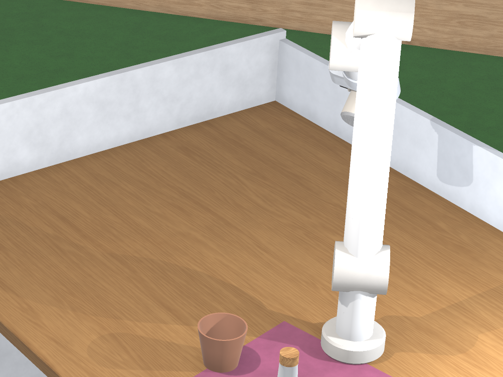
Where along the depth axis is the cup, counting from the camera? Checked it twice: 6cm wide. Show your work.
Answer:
True size ≈ 6.0 cm (your figure)
Endpoints: (200, 342), (243, 342)
Size in the image = 243 - 200 = 43 px
Focal length ≈ 1470 px
Depth = focal length × true size / size in the image = 1470 × 6.0 / 43 = 205.1 cm
